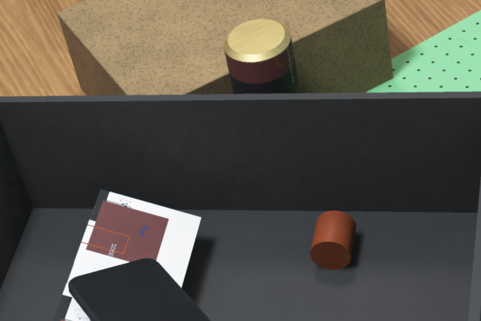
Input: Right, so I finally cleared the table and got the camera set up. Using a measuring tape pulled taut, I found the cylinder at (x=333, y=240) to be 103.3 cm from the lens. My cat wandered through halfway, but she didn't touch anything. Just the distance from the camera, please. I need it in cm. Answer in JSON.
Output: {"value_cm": 103.3}
